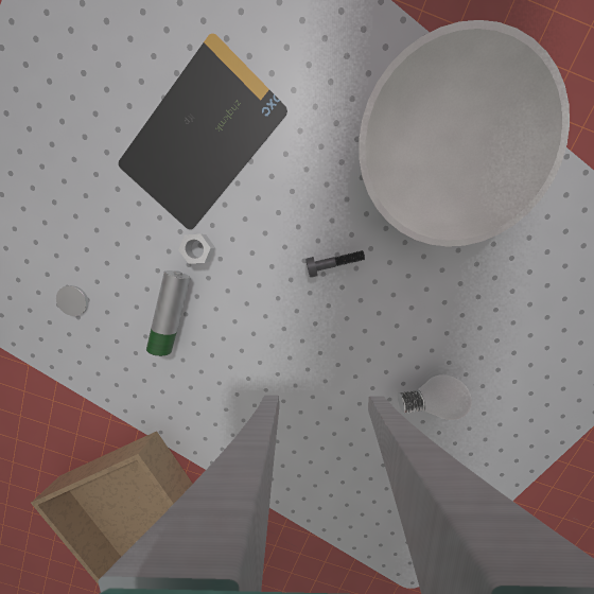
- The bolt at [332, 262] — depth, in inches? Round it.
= 6
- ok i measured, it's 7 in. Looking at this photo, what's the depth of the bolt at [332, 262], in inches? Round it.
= 7
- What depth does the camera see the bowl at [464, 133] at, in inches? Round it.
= 6
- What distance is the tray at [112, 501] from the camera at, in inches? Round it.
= 9
